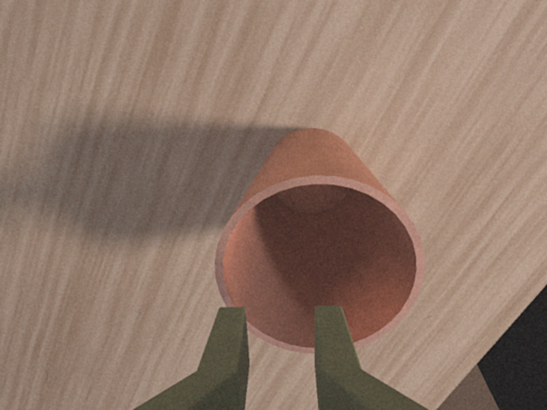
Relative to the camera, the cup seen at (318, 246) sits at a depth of 0.235 metres.
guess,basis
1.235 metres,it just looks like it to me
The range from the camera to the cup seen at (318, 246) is 0.235 metres.
